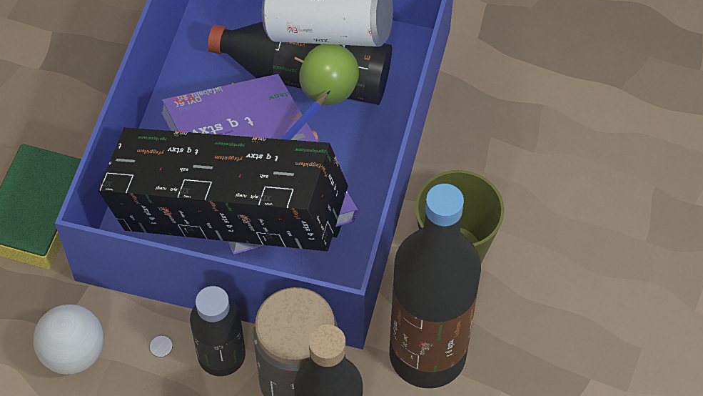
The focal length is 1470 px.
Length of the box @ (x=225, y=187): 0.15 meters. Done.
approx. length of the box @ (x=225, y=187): 0.15 meters
